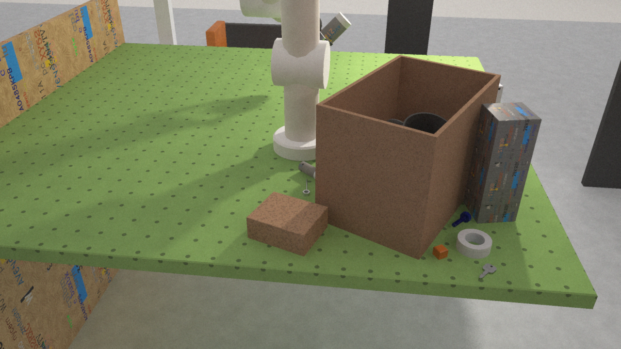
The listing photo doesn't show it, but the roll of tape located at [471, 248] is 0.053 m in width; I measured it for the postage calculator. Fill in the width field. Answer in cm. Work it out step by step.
True size = 5.3 cm (from the question)
Answer: 5.3 cm
